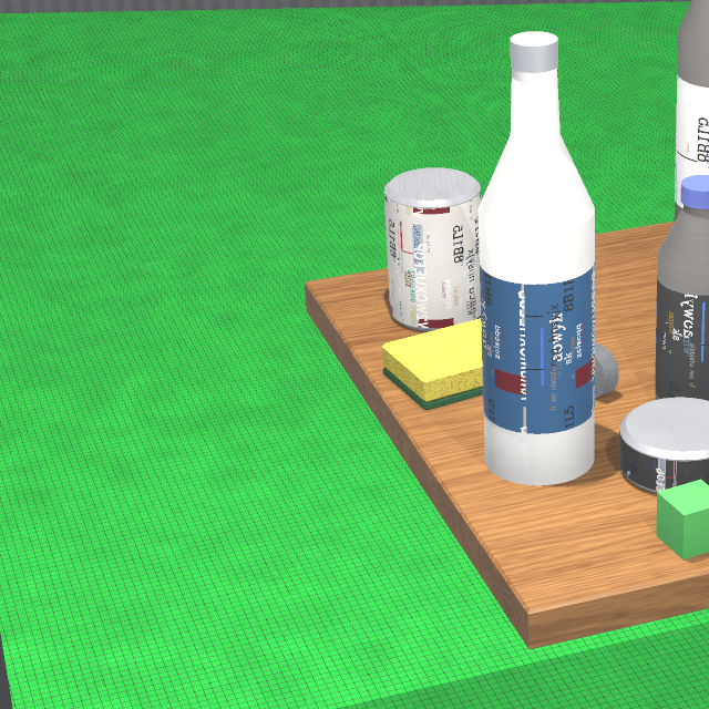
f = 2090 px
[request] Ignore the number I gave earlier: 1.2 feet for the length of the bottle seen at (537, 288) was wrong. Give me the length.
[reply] Approximately 1 foot
